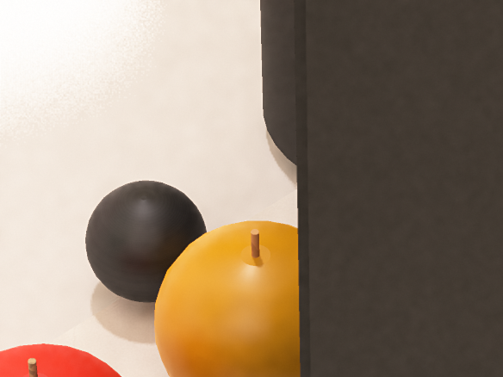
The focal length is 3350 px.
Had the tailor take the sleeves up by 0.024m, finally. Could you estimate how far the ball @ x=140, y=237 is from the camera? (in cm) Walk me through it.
Physical size ≈ 3.1 cm
Opposite edges: (97, 206), (173, 261)
Apparent size = sqrt((173 - 97)^2 + (261 - 206)^2) = 94 px
Depth = focal length * physical size / apparent size = 3350 * 3.1 / 94 = 110.5 cm
